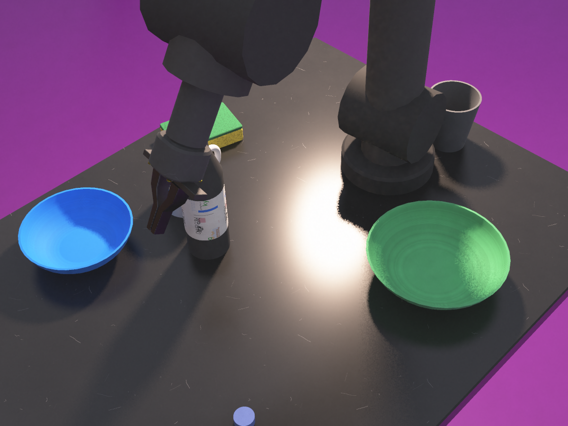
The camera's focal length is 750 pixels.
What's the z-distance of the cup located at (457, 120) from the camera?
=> Close to 44.9 in.
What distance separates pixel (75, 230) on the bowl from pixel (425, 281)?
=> approx 19.7 in
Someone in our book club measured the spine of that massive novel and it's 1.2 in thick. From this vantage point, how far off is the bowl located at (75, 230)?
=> That's 42.9 in.
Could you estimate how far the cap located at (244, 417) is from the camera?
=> 34.2 in, roughly.
